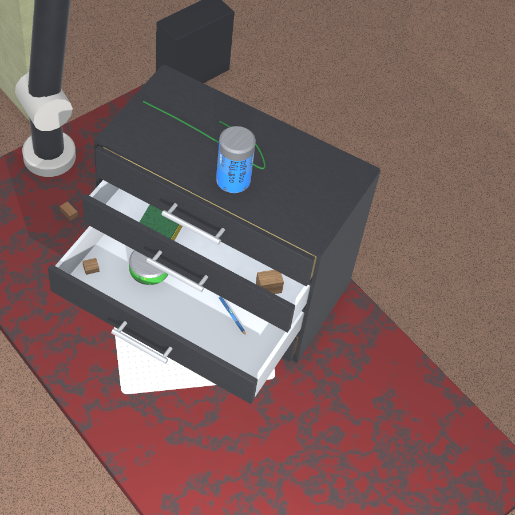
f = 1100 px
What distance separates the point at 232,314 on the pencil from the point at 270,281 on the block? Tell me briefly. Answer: Just about 0.5 feet.
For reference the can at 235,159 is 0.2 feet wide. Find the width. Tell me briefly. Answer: Based on your figure, 0.2 feet.
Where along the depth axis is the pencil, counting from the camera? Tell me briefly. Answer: The camera is 7.2 feet from the pencil.
